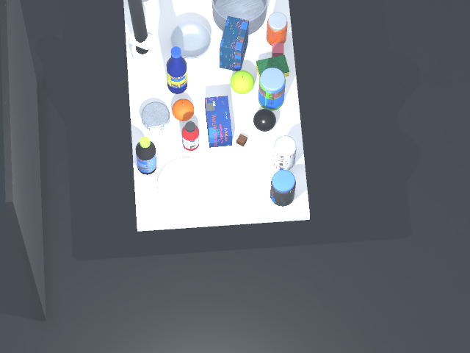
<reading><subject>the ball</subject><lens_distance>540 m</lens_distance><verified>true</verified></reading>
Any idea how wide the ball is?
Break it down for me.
540 m can't be right, so I'll go by the picture.
Depth ≈ 536.3 cm
Endpoints: (253, 120), (275, 120)
Size in the image = 275 - 253 = 22 px
Focal length ≈ 1810 px
Physical size = depth * size in the image / focal length = 536.3 * 22 / 1810 = 6.5 cm
